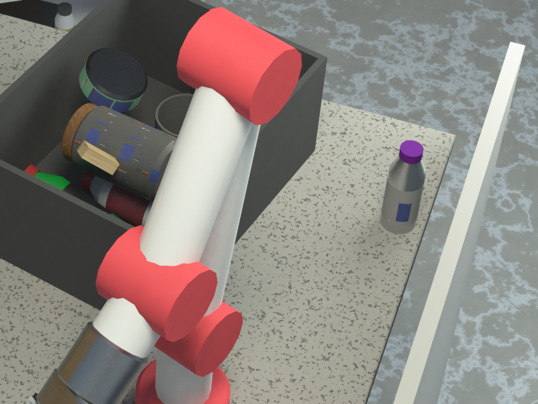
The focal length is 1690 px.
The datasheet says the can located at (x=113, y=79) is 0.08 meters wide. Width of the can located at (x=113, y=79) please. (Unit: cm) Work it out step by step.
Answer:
Physical size = 8.0 cm (from the question)
There's nothing to calculate: the width is 8.0 cm.
